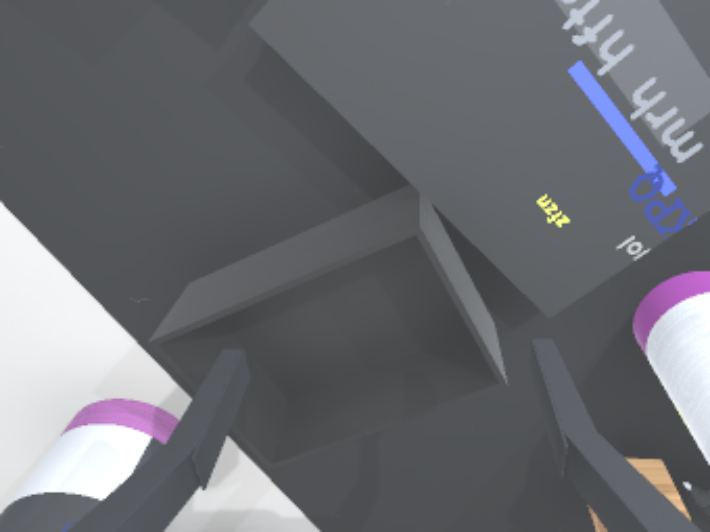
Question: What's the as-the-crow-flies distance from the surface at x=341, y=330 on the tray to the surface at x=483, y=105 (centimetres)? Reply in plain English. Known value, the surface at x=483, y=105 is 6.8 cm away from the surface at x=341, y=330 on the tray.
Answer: It's 6.8 cm, as stated.

